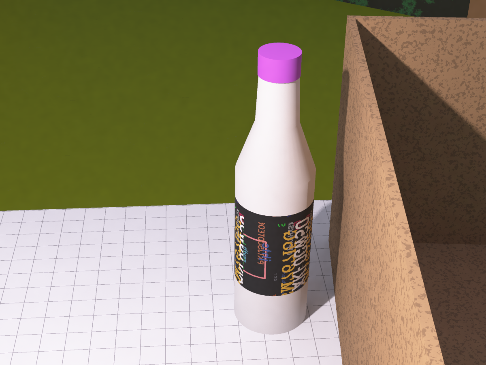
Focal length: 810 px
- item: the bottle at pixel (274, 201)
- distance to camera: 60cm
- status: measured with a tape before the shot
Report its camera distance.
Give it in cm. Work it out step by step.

Distance = 60.0 cm (given)
Answer: 60.0 cm
